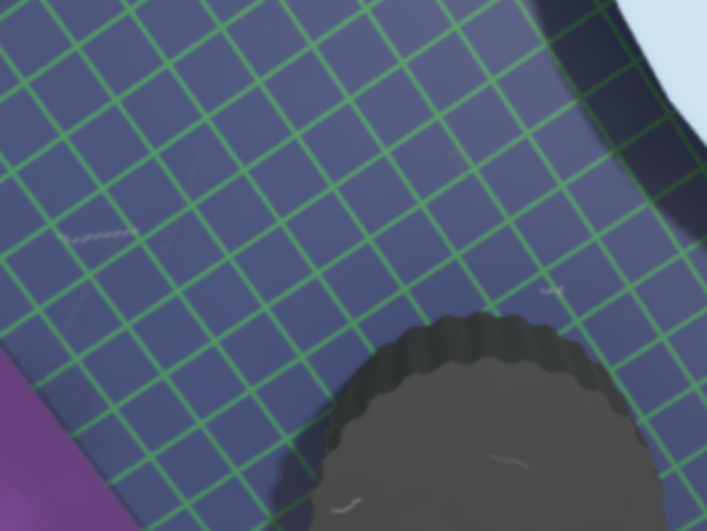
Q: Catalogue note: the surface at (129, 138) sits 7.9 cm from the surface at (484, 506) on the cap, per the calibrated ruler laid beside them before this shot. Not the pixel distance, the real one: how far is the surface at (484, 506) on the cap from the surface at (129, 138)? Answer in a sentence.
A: The vector from the surface at (484, 506) on the cap to the surface at (129, 138) has a length of 7.9 cm.
